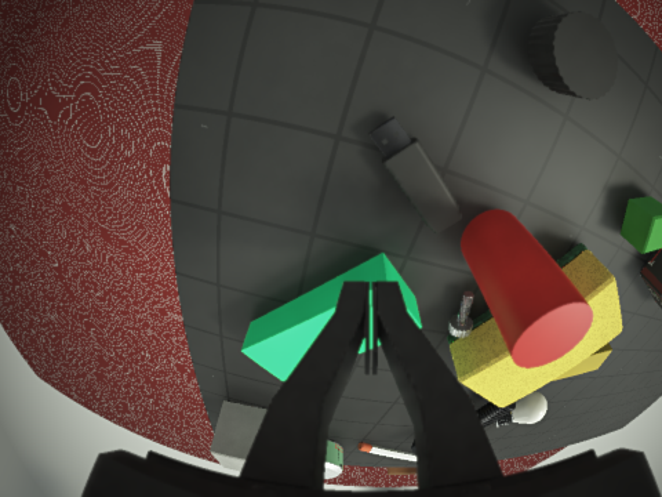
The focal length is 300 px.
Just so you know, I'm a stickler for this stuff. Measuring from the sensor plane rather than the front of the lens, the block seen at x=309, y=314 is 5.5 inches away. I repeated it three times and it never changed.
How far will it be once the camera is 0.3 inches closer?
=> 5.2 inches
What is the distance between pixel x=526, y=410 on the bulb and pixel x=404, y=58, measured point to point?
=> 10.9 inches
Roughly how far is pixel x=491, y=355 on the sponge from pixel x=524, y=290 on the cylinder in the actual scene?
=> 2.8 inches
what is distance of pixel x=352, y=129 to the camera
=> 4.3 inches
